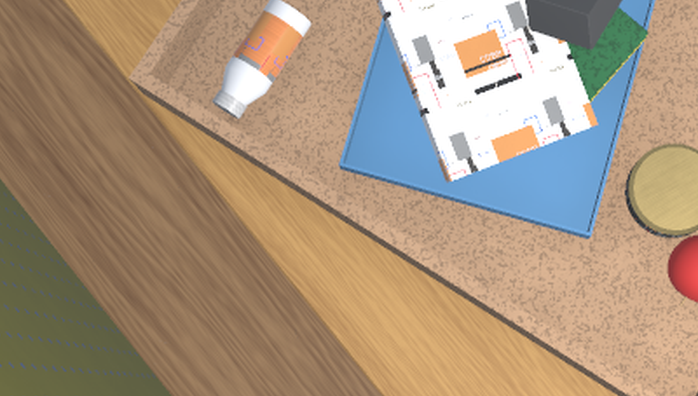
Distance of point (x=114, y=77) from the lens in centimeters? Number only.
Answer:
227
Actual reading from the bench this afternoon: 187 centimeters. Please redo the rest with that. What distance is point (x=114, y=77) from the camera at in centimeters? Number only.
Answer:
187
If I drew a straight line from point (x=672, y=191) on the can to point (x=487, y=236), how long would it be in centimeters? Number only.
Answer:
14
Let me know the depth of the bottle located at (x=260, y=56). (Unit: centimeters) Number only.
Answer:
115
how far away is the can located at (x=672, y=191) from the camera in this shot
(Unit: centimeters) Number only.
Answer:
113
